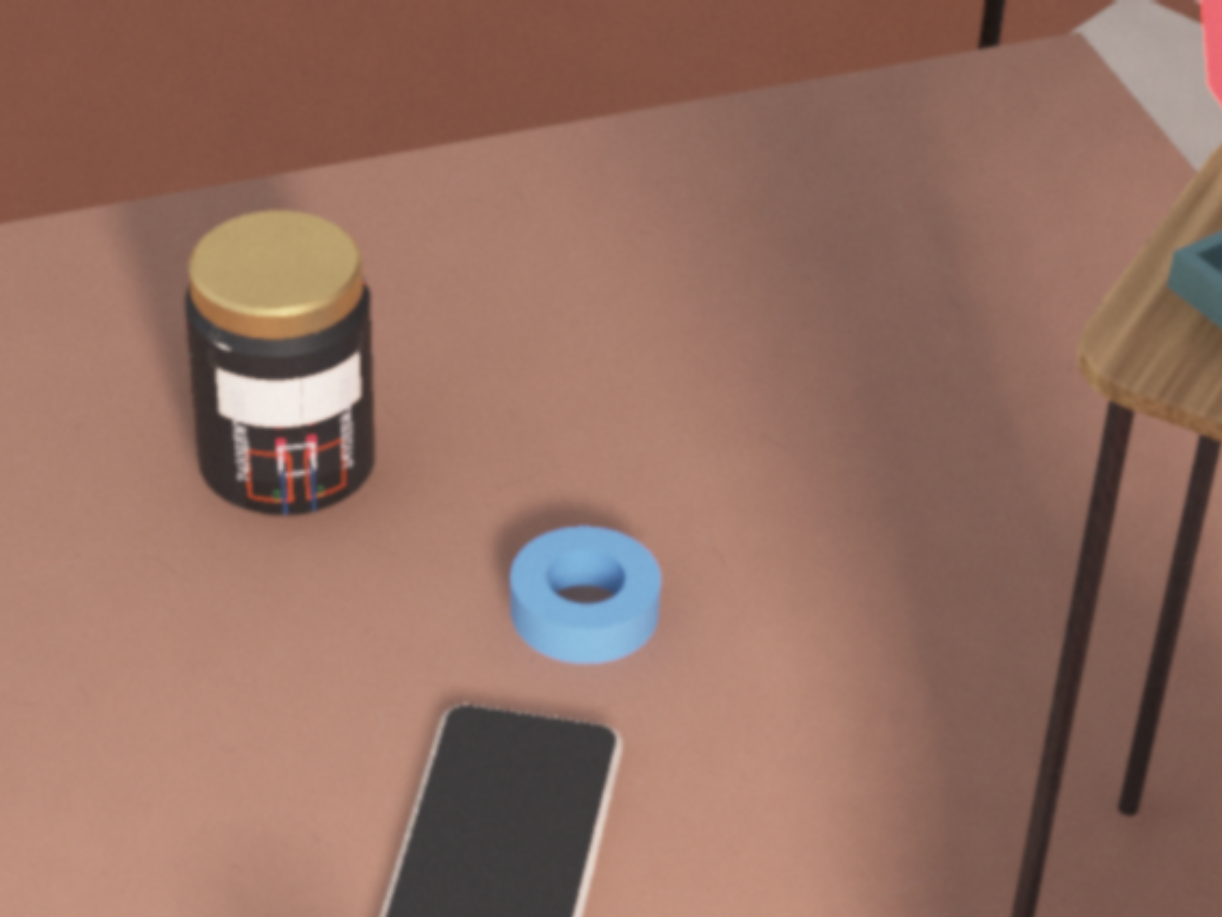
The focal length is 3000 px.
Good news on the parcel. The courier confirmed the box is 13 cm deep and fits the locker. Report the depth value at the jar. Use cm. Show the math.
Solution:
Actual size ≈ 12.3 cm
Edges: (270, 214), (295, 513)
Size in the image = √((295 - 270)² + (513 - 214)²) = 300 px
Depth = focal length · actual size / size in the image = 3000 · 12.3 / 300 = 123.0 cm
